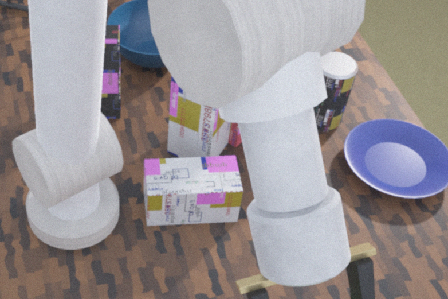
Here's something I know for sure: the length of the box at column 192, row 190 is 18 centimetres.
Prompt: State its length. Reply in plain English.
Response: It's 18 centimetres long.

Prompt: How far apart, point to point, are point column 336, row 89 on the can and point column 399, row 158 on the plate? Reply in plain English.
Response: It comes to 20.4 centimetres.

